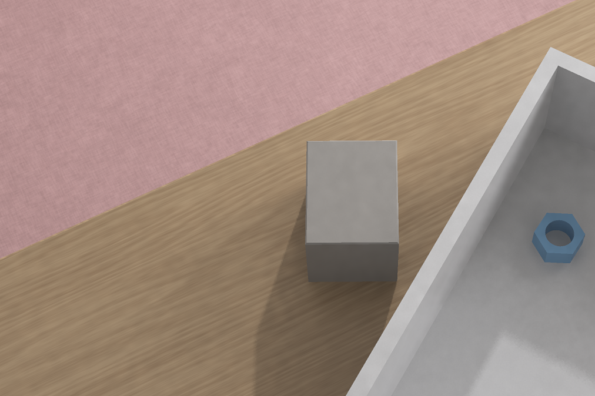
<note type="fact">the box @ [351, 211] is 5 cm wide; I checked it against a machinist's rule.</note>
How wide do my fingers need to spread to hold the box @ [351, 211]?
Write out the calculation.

Physical span = 5.0 cm, as given
There's nothing to calculate: the width is 5.0 cm.
